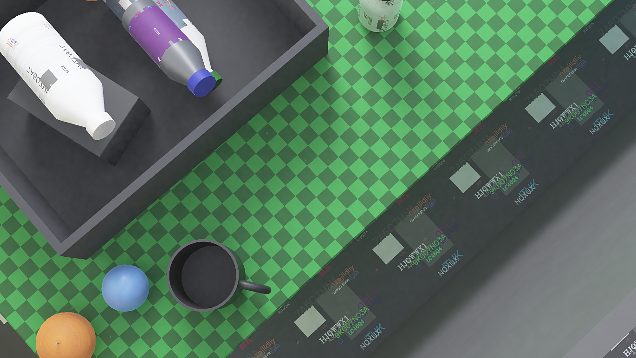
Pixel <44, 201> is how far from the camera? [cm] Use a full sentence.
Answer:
Along the camera's viewing axis, pixel <44, 201> is 111.4 centimetres out.
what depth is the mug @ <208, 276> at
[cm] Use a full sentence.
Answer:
In camera coordinates, the mug @ <208, 276> has a depth of 111.8 centimetres.
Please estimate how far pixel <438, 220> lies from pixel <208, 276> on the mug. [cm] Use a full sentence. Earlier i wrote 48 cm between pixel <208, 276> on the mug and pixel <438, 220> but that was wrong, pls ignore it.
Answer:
Pixel <208, 276> on the mug and pixel <438, 220> are 74.3 centimetres apart.
